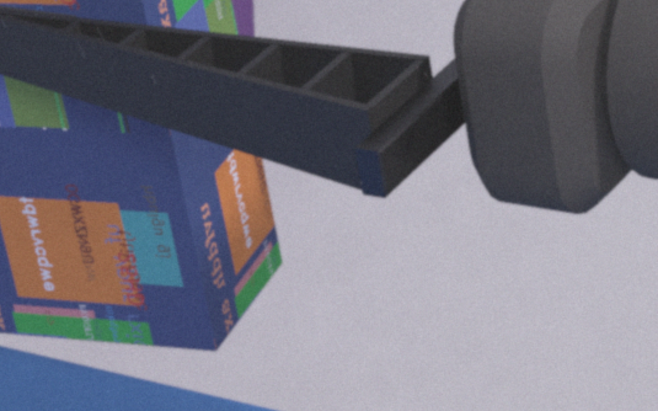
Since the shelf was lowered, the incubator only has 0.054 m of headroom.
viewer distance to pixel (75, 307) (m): 0.667
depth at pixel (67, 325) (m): 0.671
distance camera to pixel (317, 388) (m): 2.01
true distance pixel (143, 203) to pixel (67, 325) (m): 0.045
